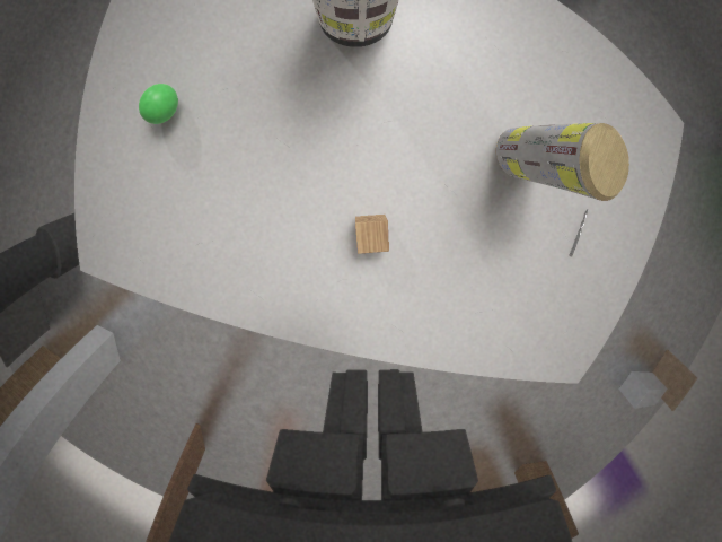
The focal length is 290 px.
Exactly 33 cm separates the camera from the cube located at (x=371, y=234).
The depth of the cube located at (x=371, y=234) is 33 cm.
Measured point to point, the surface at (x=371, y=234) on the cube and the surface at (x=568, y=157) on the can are 22 cm apart.
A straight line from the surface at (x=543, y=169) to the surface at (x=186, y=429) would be 320 cm long.
